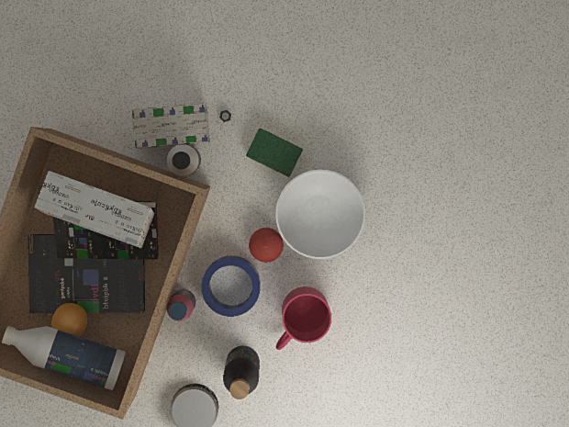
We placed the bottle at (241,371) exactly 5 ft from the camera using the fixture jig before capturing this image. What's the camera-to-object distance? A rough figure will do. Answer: 5 ft
